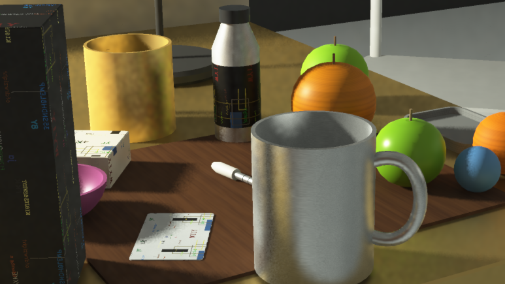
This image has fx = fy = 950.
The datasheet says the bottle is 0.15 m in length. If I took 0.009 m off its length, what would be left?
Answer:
That comes to 0.141 m.
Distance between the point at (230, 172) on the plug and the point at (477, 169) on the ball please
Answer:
0.24 m
